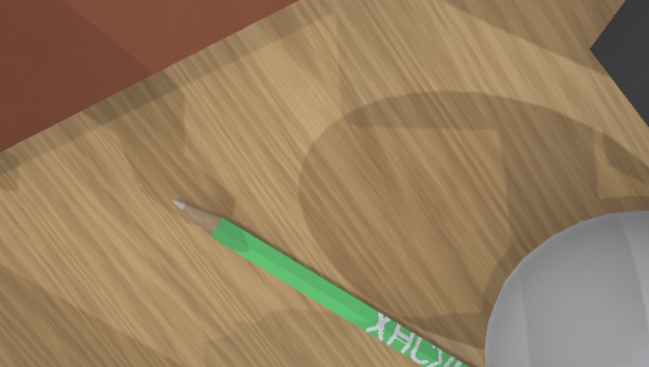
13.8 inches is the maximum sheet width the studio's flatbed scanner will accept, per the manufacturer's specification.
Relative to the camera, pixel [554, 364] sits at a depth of 5.2 inches.
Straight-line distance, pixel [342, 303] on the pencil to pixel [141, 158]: 2.8 inches.
